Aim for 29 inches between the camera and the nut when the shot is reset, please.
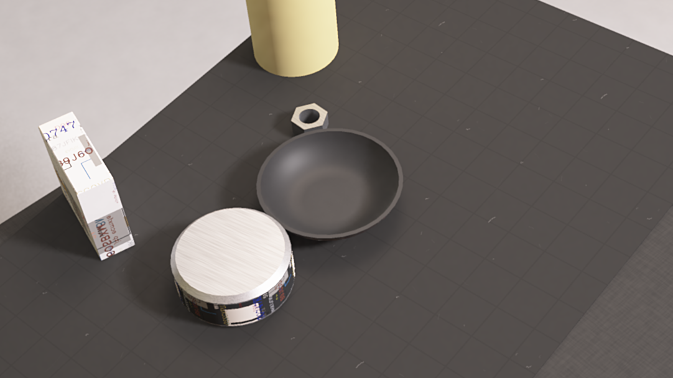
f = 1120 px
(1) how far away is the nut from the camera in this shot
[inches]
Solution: 35.2
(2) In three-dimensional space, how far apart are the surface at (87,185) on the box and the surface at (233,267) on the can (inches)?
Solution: 4.6
